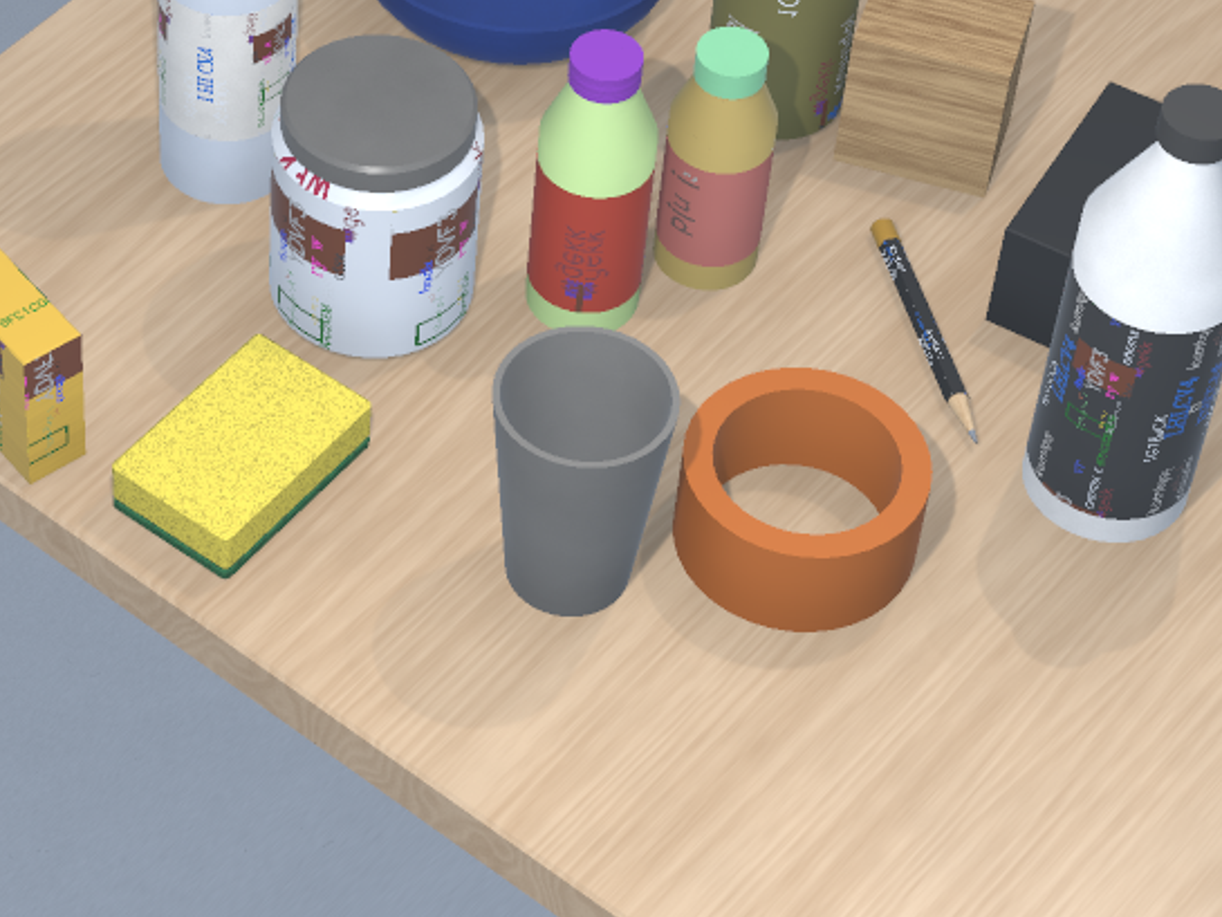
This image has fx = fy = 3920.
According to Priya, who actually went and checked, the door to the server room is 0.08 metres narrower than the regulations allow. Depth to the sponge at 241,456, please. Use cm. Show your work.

Physical size ≈ 6.8 cm
Endpoints: (186, 396), (296, 511)
Size in pixels = √((296 − 186)² + (511 − 396)²) = 159 px
Depth = focal length × physical size ÷ size in pixels = 3920 × 6.8 ÷ 159 = 167.6 cm
